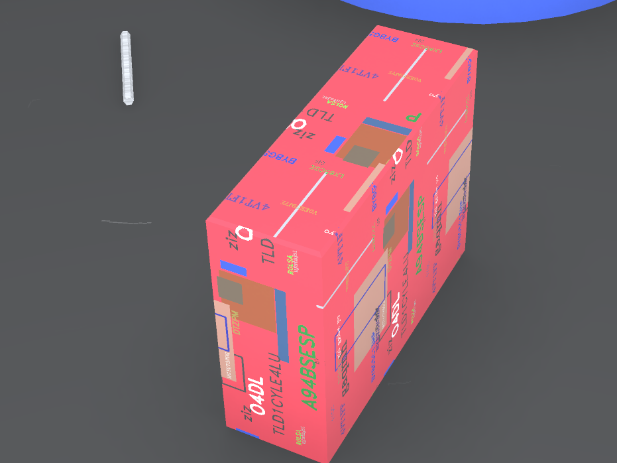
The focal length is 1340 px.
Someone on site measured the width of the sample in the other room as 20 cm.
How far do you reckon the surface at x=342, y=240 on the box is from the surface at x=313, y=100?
My estimate is 4.6 cm.
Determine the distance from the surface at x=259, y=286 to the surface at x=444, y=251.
About 8 cm.
